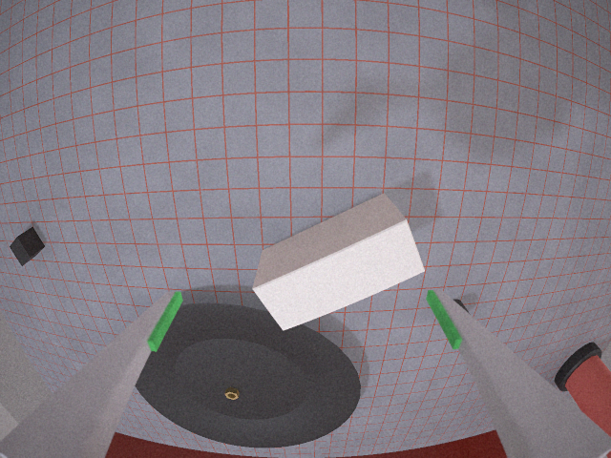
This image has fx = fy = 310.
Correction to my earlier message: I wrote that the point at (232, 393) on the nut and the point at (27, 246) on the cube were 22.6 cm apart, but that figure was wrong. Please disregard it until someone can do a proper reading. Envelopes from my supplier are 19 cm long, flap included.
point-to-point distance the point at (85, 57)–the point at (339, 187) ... 21.5 cm
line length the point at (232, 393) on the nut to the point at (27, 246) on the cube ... 25 cm
